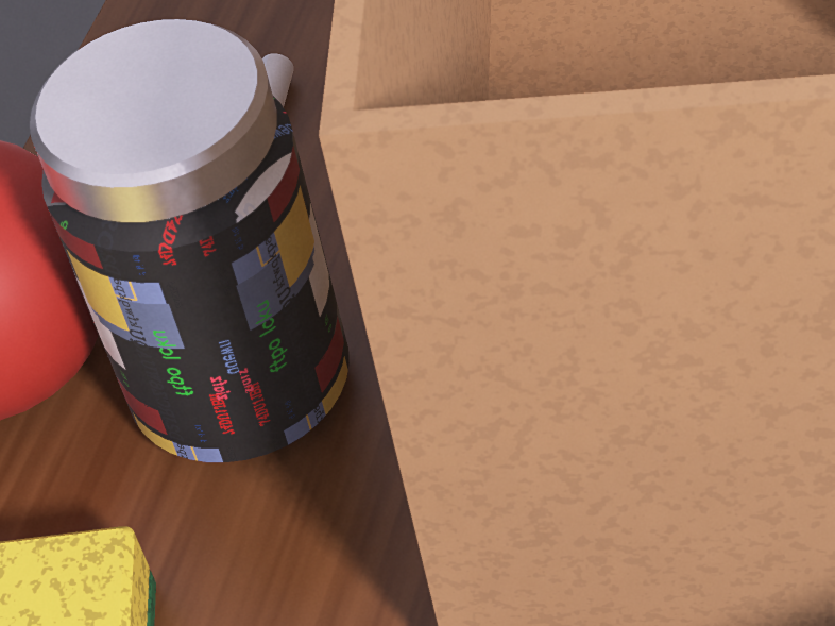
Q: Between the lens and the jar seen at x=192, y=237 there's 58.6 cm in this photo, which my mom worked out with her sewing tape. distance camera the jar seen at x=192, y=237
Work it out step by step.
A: Distance from the camera ≈ 58.6 cm (your figure)
So the depth is 58.6 cm.
